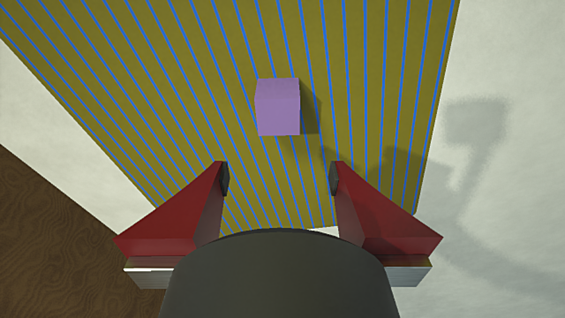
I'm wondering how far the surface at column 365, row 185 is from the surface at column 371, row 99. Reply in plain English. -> Straight-line distance, the surface at column 371, row 99 to the surface at column 365, row 185: 162 millimeters.
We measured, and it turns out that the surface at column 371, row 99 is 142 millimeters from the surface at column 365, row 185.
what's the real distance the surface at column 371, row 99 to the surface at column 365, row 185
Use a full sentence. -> From the surface at column 371, row 99 to the surface at column 365, row 185 it is 142 millimeters.
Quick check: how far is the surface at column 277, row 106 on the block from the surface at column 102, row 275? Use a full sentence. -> The vector from the surface at column 277, row 106 on the block to the surface at column 102, row 275 has a length of 546 millimeters.
